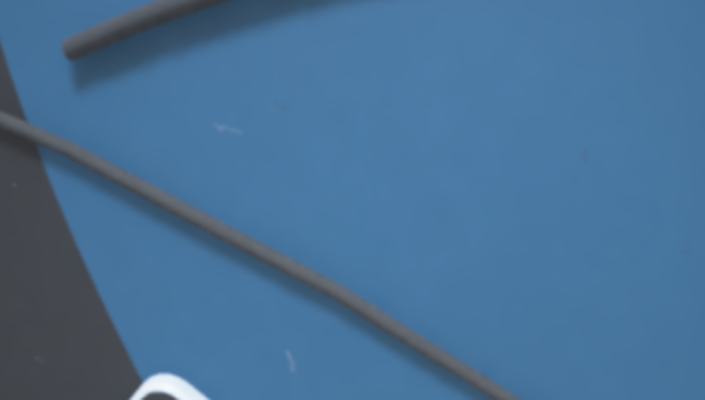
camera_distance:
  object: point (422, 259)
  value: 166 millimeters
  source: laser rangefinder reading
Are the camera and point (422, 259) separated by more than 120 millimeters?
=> yes
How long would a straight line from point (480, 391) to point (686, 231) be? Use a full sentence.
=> From point (480, 391) to point (686, 231) it is 77 millimeters.
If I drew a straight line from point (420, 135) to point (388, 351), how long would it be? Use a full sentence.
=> The Euclidean distance from point (420, 135) to point (388, 351) measures 63 millimeters.
